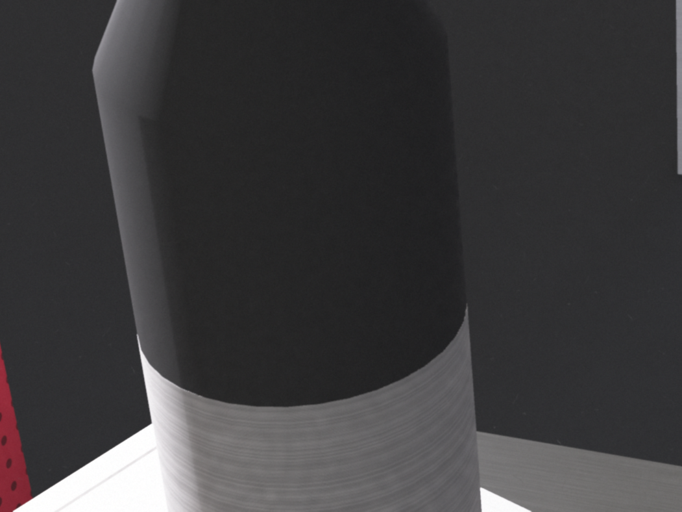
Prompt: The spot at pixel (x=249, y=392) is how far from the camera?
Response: The spot at pixel (x=249, y=392) sits 19.6in from the camera.

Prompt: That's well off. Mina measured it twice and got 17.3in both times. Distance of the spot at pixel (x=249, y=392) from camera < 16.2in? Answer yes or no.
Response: no

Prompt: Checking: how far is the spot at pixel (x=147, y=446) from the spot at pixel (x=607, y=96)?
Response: Going straight from the spot at pixel (x=147, y=446) to the spot at pixel (x=607, y=96) covers 106.1in.

